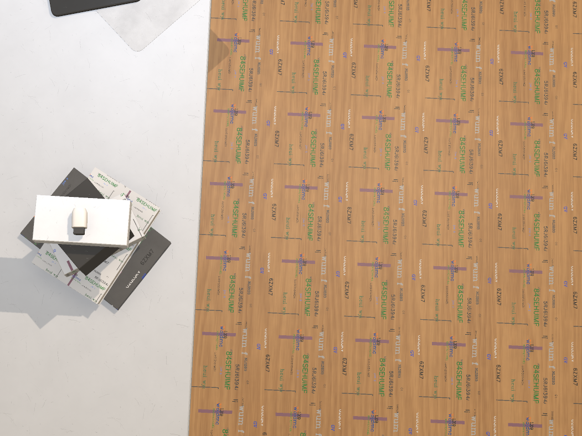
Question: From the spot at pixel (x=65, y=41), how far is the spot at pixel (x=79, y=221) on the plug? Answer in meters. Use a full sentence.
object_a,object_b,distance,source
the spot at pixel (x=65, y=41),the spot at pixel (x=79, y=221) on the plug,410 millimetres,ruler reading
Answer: In the real scene, the spot at pixel (x=79, y=221) on the plug and the spot at pixel (x=65, y=41) are separated by 0.41 meters, point to point.

